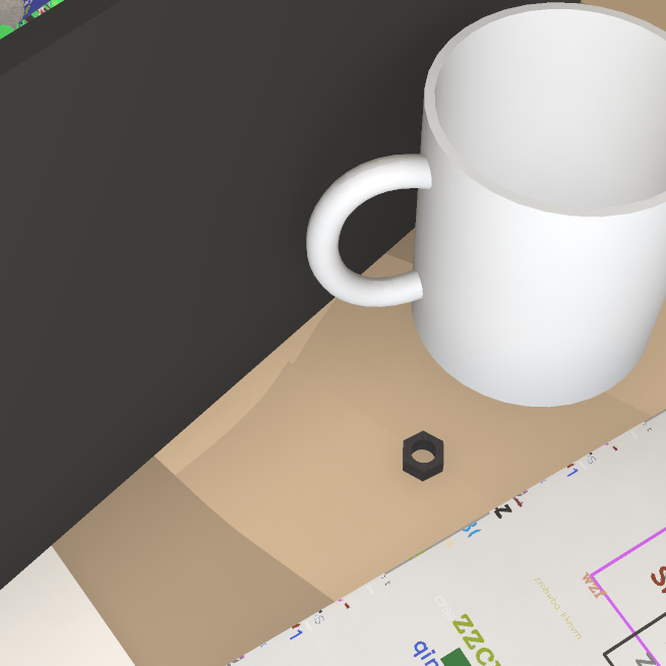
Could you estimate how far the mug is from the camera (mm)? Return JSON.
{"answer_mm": 390}
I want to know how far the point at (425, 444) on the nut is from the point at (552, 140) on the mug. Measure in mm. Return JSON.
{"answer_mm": 114}
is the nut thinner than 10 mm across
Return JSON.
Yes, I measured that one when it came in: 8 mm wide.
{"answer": true}
